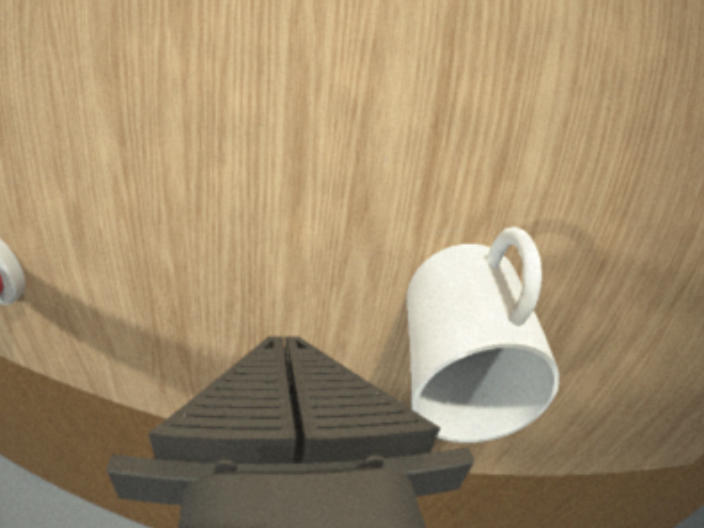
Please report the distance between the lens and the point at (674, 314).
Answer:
About 0.29 metres
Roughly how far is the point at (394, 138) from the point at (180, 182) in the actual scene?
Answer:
About 0.152 metres
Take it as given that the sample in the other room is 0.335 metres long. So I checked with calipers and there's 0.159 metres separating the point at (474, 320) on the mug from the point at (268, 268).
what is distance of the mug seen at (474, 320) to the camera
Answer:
About 0.204 metres
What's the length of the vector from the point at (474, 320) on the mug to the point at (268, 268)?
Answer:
0.159 metres
